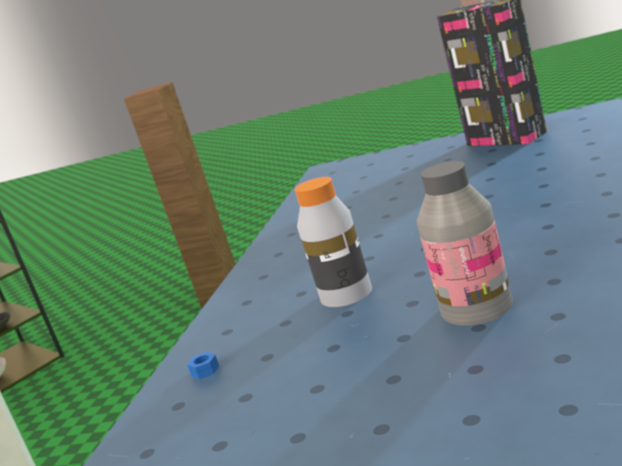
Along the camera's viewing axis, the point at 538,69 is 168.1 inches out.
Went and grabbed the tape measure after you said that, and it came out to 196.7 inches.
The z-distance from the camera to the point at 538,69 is 196.7 inches.
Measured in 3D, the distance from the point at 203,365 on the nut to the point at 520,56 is 23.8 inches.
